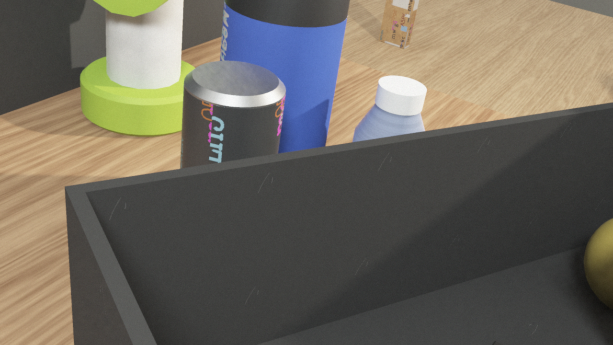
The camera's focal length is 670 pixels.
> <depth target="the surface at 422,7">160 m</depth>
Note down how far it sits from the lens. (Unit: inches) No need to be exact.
Roughly 159 inches. The 160 m figure must have the wrong number or unit.
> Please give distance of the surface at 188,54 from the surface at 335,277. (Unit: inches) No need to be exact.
16 inches.
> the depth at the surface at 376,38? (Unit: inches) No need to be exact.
135 inches.
